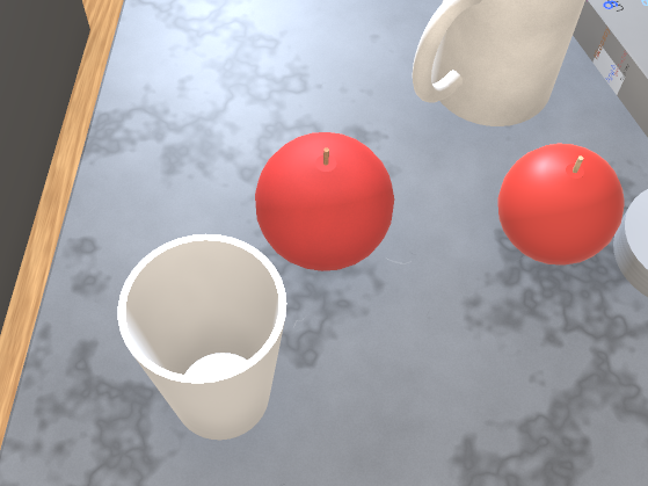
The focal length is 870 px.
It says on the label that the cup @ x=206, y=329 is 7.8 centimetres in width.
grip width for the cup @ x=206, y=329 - 7.8 centimetres
